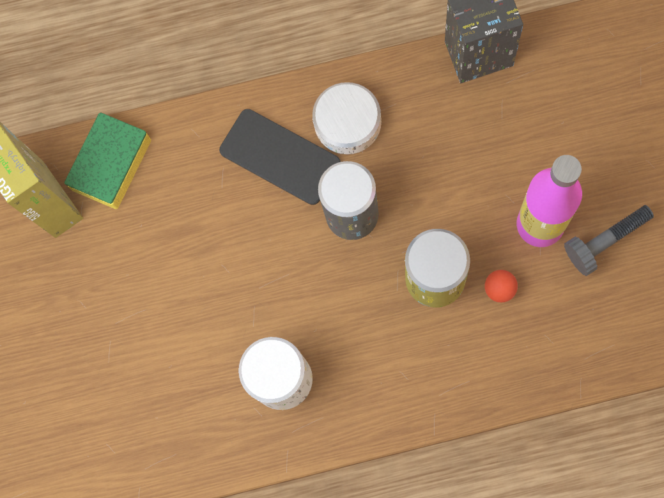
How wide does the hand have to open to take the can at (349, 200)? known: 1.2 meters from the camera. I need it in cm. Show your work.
Depth ≈ 120.0 cm (given)
Edges: (323, 208), (375, 192)
Size in pixels = √((375 - 323)² + (208 - 192)²) = 54 px
Focal length ≈ 1100 px
Physical size = depth · size in pixels / focal length = 120.0 · 54 / 1100 = 5.9 cm
